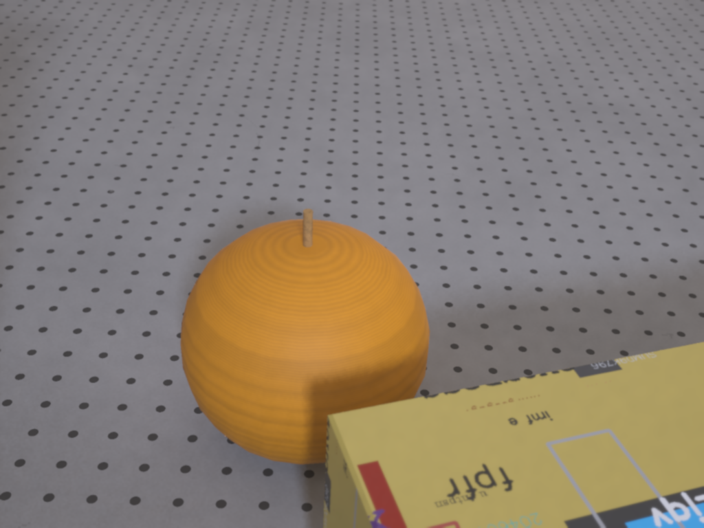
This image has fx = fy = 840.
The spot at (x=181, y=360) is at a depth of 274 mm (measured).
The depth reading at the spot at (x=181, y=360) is 274 mm.
